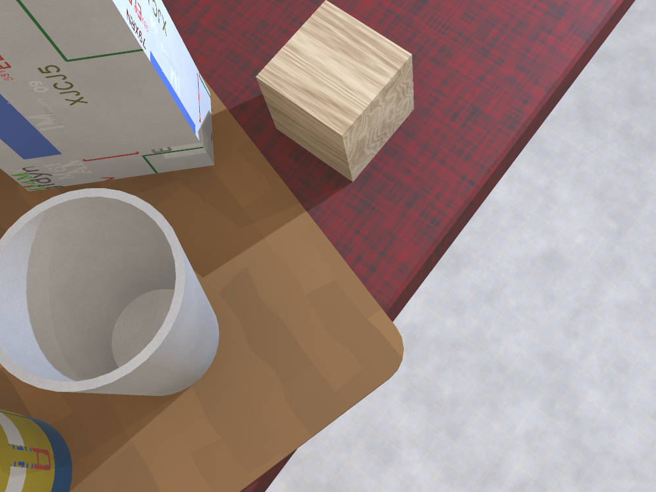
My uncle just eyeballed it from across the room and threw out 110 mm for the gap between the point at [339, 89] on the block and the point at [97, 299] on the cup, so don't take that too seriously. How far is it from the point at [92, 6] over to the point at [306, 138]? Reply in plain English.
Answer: Approximately 113 mm.
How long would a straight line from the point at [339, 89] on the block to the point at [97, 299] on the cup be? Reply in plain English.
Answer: Straight line: 123 mm.
